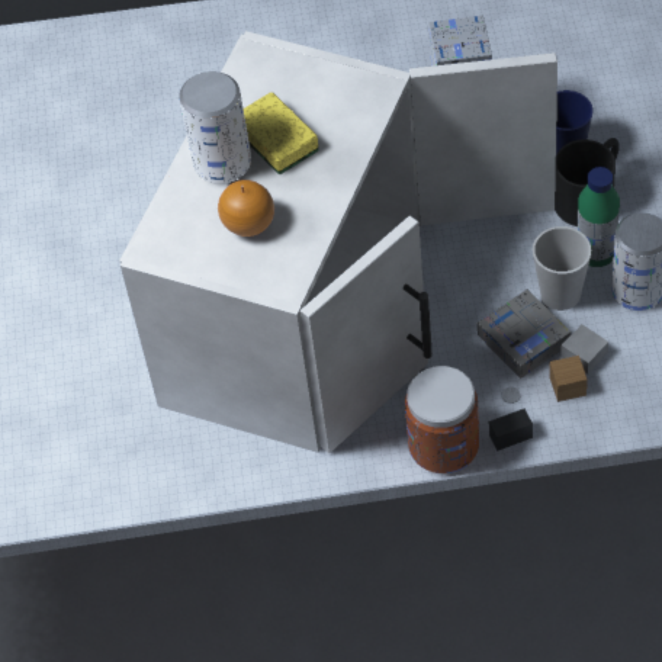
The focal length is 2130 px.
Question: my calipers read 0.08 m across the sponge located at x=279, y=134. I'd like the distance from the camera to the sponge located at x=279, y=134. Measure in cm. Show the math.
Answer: Real size ≈ 8.0 cm (from the question)
Edges: (257, 153), (295, 115)
Size in the image = √((295 - 257)² + (153 - 115)²) = 54 px
Depth = focal length × real size / size in the image = 2130 × 8.0 / 54 = 315.6 cm
